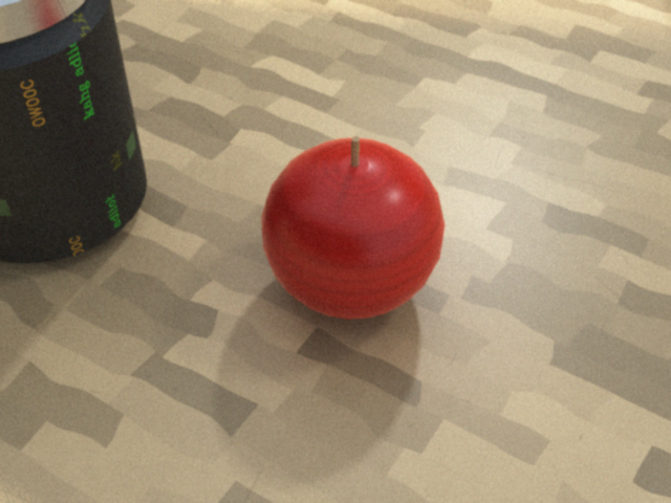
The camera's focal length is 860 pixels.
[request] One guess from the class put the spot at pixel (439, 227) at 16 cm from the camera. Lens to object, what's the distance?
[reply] The camera is separated from the spot at pixel (439, 227) by 27.5 cm.
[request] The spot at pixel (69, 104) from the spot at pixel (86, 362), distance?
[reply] In the real scene, the spot at pixel (69, 104) and the spot at pixel (86, 362) are separated by 8.4 cm, point to point.
